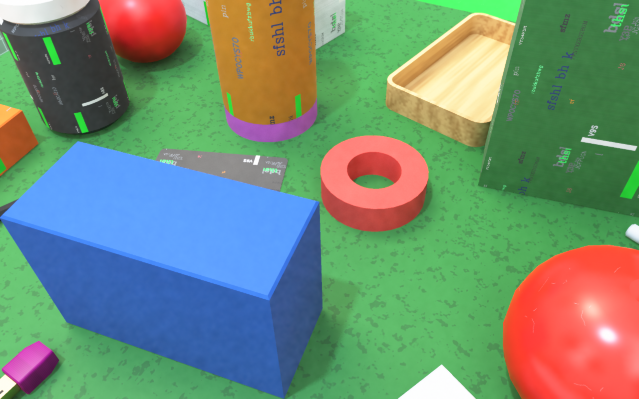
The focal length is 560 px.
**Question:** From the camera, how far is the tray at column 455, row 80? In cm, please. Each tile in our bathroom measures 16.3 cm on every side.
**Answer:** 41.7 cm

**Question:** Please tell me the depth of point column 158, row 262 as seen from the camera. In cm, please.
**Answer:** 20.6 cm

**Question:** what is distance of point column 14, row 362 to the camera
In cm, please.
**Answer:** 25.3 cm

